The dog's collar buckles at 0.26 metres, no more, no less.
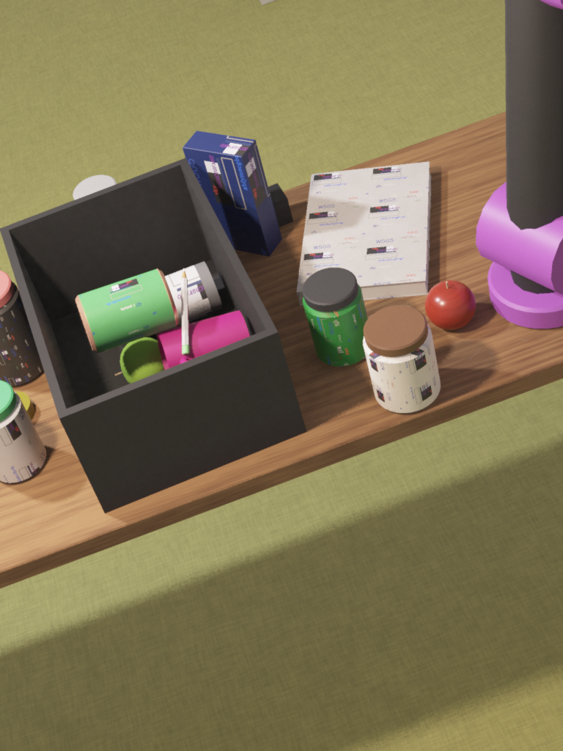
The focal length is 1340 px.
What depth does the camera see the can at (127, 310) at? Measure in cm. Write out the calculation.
Actual size ≈ 7.2 cm
Endpoints: (118, 281), (137, 339)
Apparent size = √((137 - 118)² + (339 - 281)²) = 61 px
Depth = focal length · actual size / apparent size = 1340 · 7.2 / 61 = 158.2 cm
